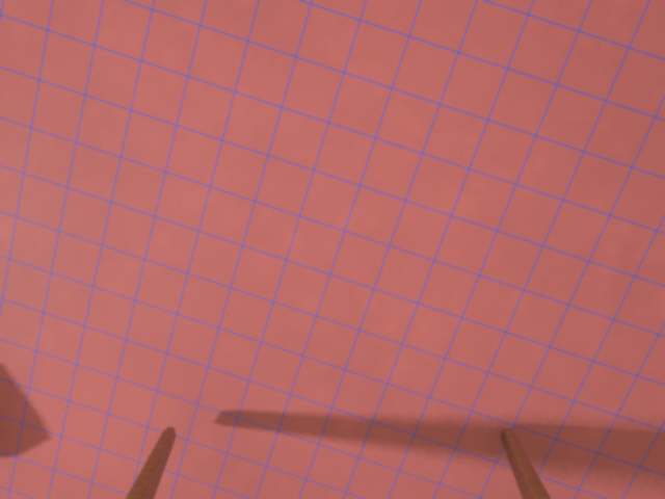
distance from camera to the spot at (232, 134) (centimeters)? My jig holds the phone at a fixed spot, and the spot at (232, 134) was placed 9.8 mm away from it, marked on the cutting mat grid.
That 9.8 mm doesn't fit this picture. I'd estimate 9.8 centimetres.
